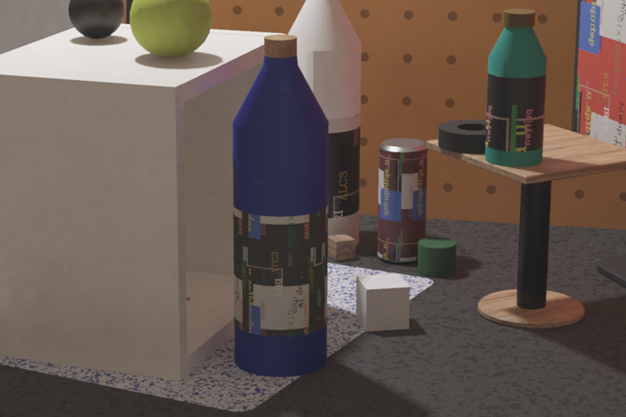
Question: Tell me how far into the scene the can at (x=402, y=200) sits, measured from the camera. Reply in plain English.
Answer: 197 centimeters or so.

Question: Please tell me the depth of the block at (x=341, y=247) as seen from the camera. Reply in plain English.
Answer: Close to 200 centimeters.

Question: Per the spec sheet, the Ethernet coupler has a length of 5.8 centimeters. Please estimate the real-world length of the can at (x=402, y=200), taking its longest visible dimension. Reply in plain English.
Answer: Around 14 centimeters long.

